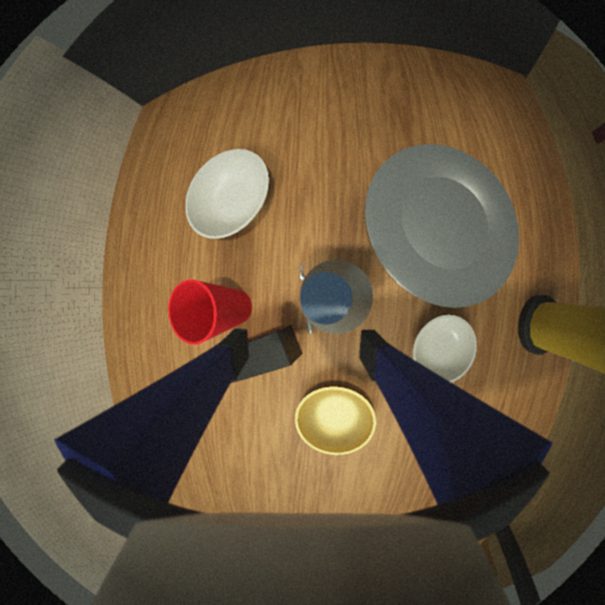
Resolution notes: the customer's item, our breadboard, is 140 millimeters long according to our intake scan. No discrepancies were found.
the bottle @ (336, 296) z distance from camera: 133 millimeters
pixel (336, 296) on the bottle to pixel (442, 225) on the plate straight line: 241 millimeters
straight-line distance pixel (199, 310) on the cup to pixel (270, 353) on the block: 117 millimeters
